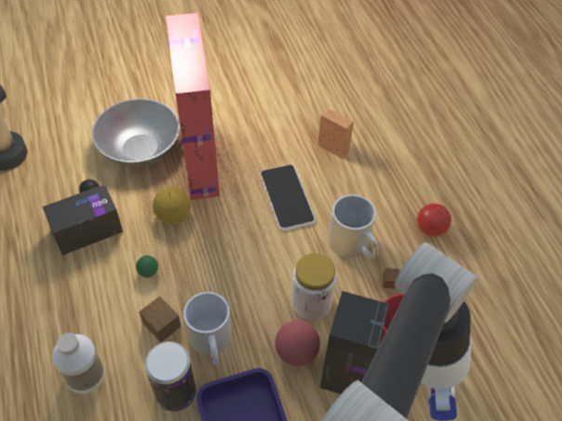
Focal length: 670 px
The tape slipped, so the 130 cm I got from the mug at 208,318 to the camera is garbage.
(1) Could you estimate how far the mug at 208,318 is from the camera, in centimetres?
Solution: 115 cm
